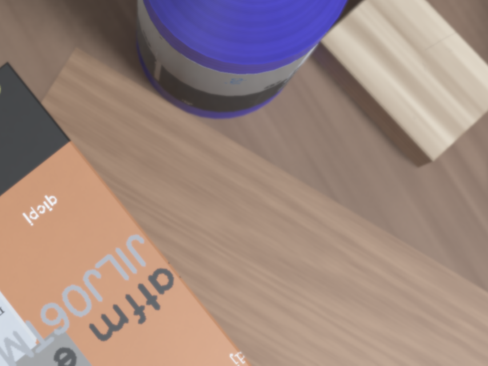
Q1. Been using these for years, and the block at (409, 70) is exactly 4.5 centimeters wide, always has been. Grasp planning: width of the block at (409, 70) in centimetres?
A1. 4.5 centimeters.

